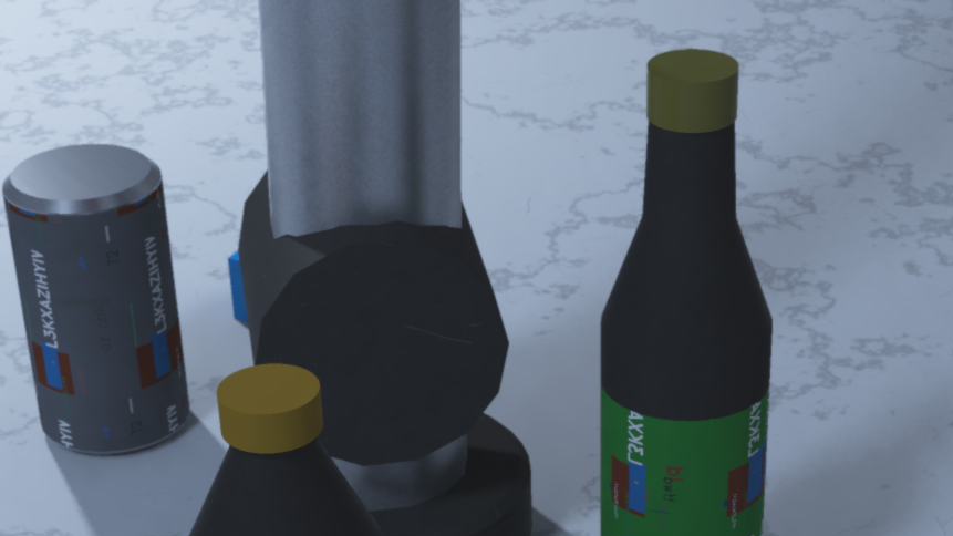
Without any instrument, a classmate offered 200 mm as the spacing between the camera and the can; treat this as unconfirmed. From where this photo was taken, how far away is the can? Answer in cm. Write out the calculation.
Real size ≈ 6.5 cm
Edge pixels: (22, 310), (175, 289)
Size in the image = √((175 − 22)² + (310 − 289)²) = 154 px
Focal length ≈ 2170 px
Depth = focal length × real size ÷ size in the image = 2170 × 6.5 ÷ 154 = 91.6 cm
